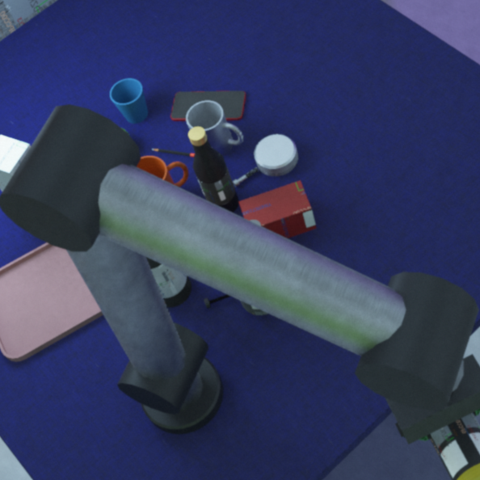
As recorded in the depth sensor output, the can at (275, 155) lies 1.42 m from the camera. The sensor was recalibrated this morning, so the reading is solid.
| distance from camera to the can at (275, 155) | 1.42 m |
